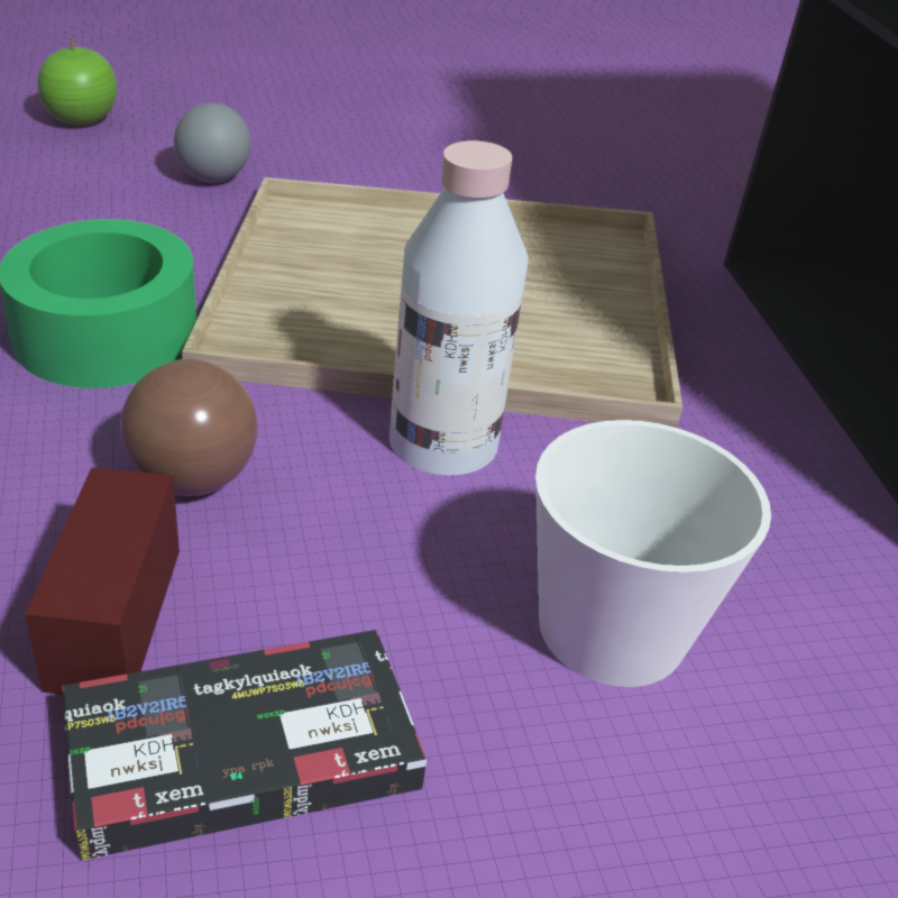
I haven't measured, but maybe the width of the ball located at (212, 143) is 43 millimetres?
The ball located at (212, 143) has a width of 54 millimetres.
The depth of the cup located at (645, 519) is 477 millimetres.
